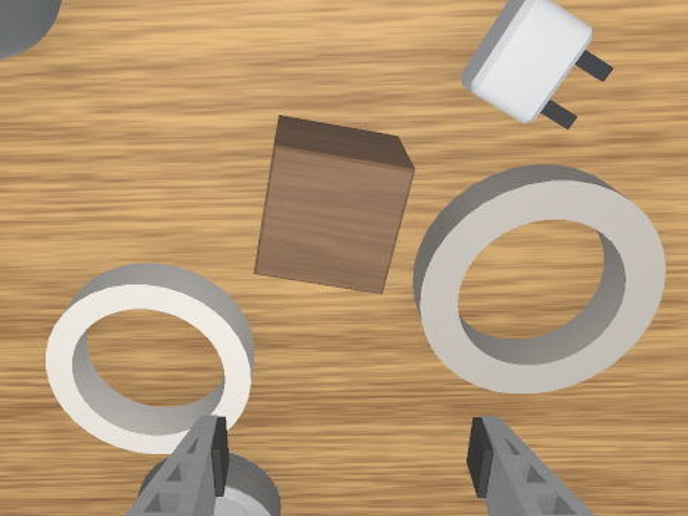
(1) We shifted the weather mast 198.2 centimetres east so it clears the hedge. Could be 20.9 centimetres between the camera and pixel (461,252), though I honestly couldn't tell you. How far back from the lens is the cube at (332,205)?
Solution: ~24.9 centimetres
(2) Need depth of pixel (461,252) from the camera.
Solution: ~29.3 centimetres
